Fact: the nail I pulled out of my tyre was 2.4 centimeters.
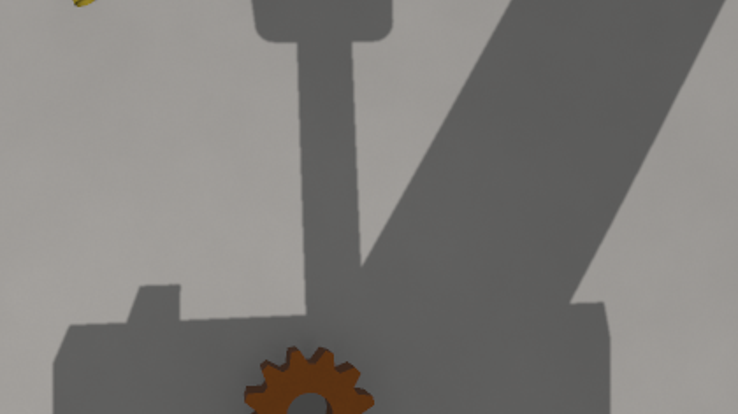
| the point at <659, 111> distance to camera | 24.9 centimeters |
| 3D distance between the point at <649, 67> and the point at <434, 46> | 7 centimeters |
